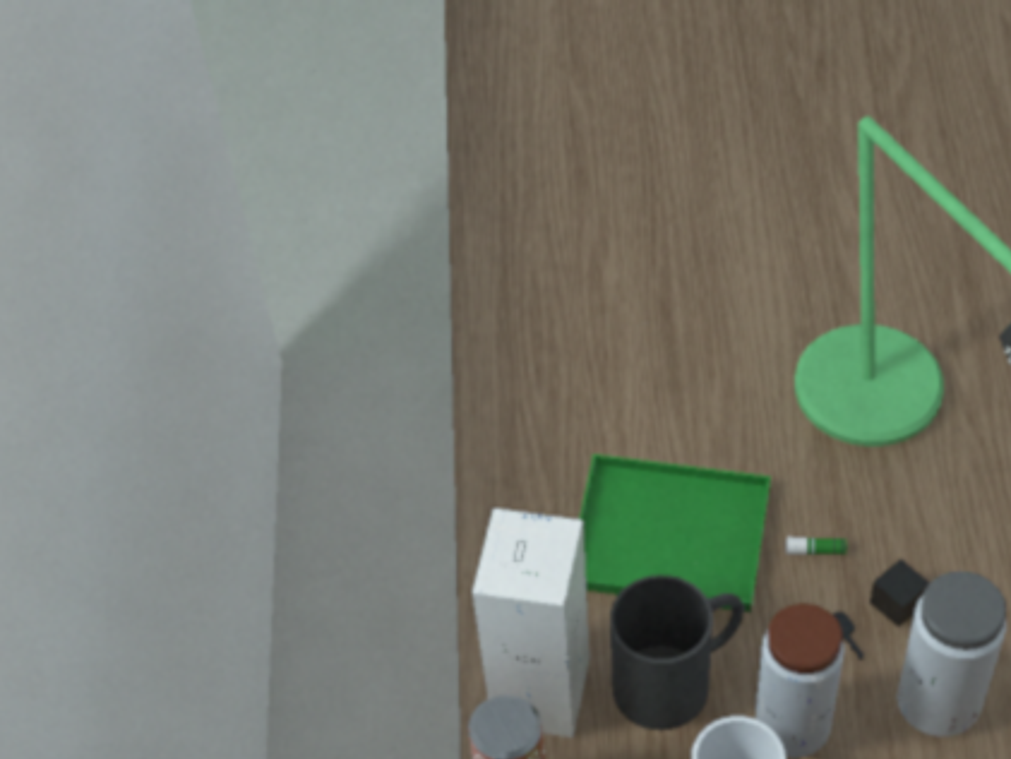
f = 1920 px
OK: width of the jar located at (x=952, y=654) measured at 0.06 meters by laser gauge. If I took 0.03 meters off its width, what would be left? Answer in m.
0.03 meters

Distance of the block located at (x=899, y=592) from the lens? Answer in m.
1.5 meters

